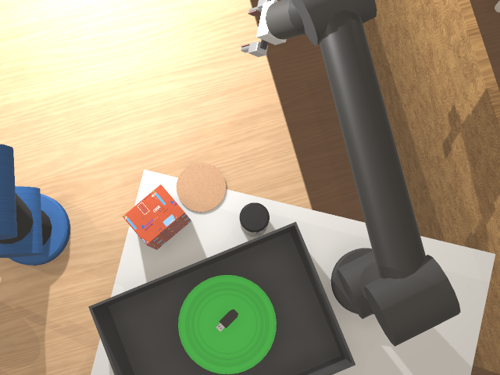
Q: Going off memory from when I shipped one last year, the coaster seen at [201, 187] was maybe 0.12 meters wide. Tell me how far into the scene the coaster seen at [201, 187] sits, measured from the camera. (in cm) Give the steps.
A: Actual span ≈ 9.3 cm
Endpoints: (176, 187), (225, 187)
Apparent span = 225 - 176 = 49 px
Focal length ≈ 840 px
Depth = focal length · actual span / apparent span = 840 · 9.3 / 49 = 159.4 cm
